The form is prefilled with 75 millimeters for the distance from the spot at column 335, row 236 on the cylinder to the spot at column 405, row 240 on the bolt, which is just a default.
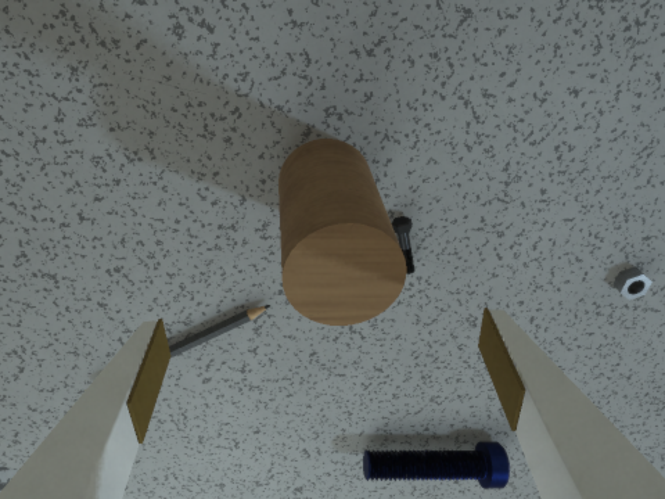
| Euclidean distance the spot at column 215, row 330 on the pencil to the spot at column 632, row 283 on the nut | 248 millimeters |
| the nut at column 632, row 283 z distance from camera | 323 millimeters |
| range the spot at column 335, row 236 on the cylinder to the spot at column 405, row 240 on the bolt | 100 millimeters |
